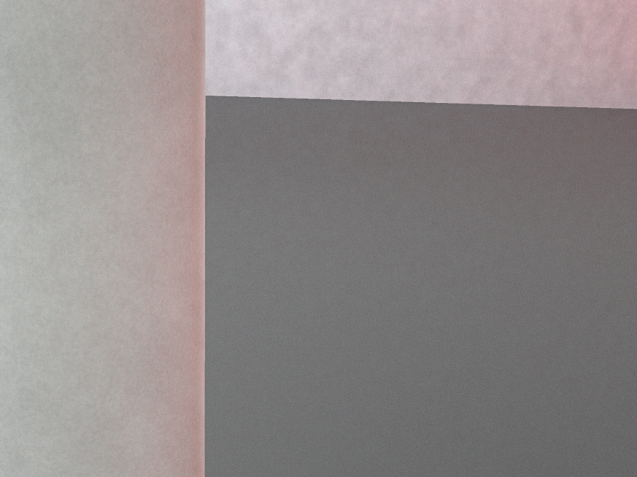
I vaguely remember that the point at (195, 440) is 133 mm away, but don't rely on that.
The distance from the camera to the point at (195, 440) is 250 mm.
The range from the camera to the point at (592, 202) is 2402 mm.
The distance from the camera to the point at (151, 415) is 236 mm.
